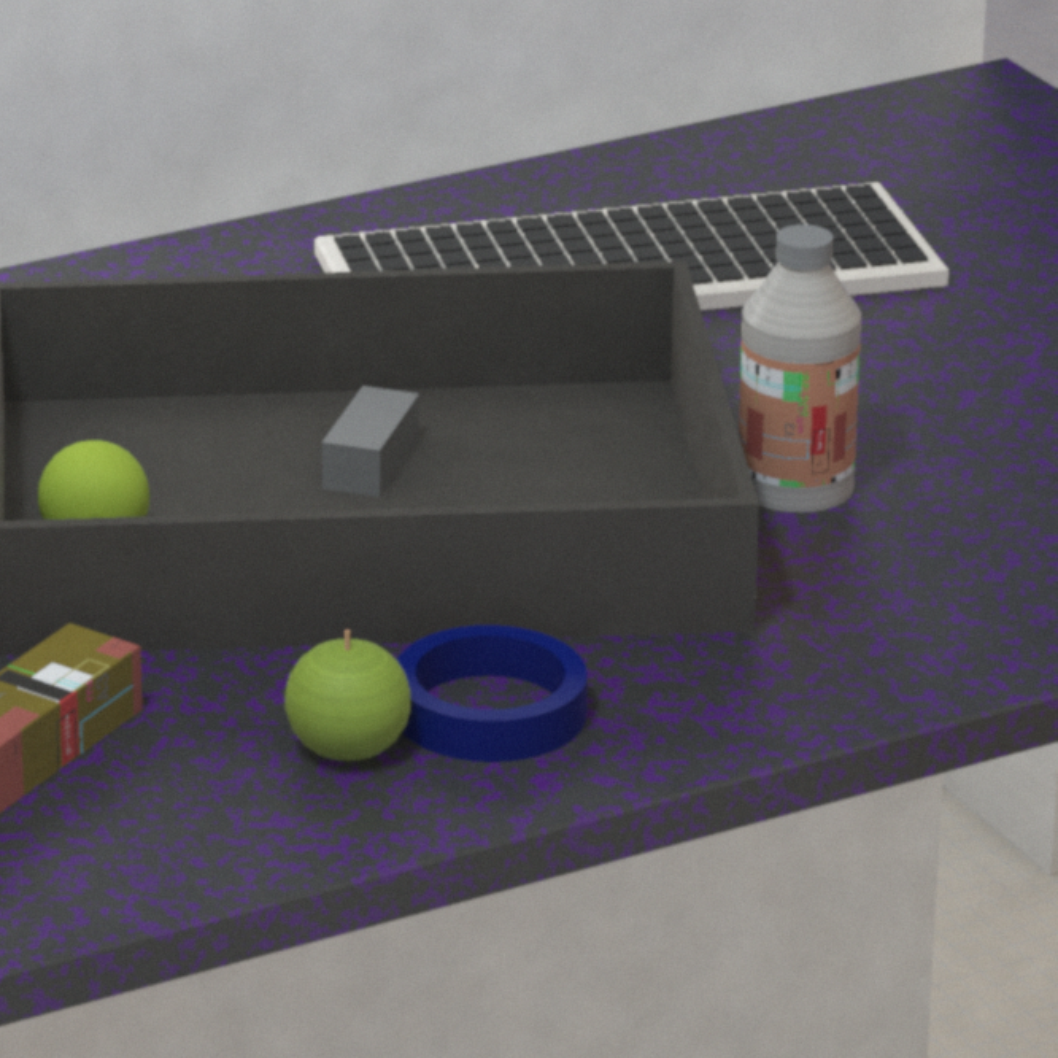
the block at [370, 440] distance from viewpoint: 2.71 metres.
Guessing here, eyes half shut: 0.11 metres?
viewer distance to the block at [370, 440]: 2.71 metres.
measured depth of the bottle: 2.66 metres.
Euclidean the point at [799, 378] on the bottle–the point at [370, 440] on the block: 0.24 metres.
